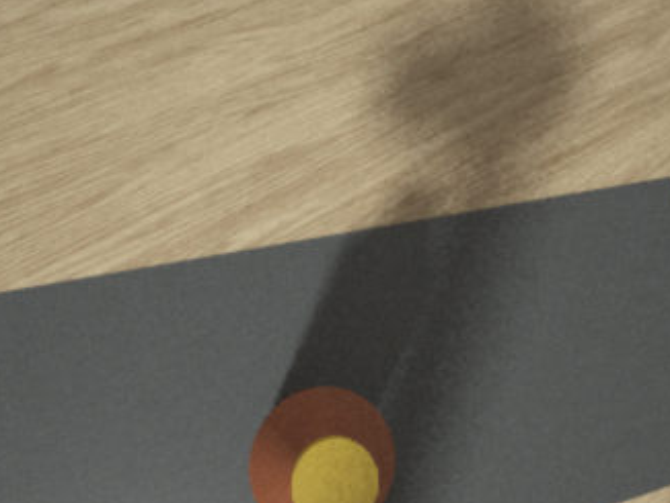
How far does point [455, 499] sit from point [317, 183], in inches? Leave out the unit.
10.3
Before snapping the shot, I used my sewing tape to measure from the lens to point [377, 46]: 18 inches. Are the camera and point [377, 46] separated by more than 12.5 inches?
Yes.
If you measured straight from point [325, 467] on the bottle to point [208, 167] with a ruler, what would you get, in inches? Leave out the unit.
11.3
